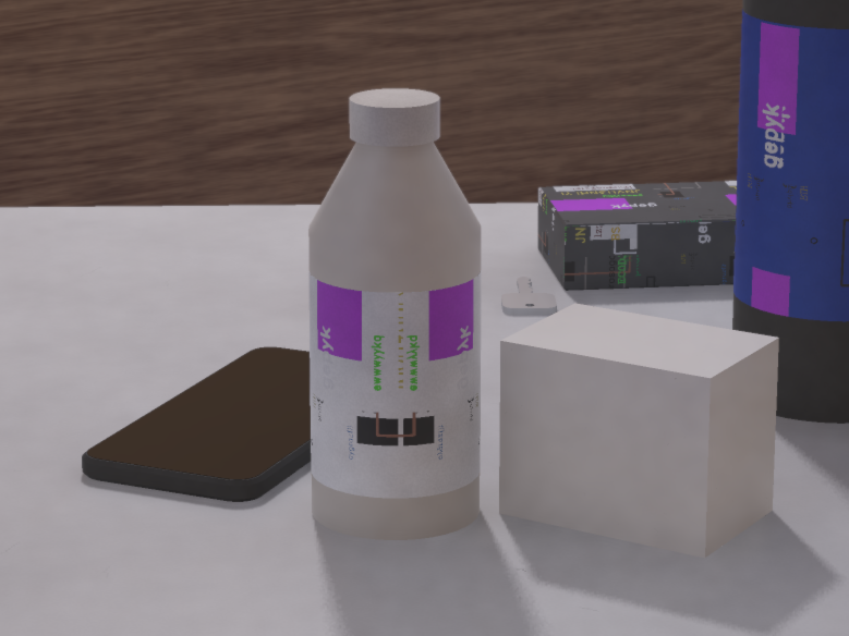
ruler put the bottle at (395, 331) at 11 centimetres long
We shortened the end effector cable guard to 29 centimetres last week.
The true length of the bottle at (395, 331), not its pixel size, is 11 centimetres.
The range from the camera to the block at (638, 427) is 67 centimetres.
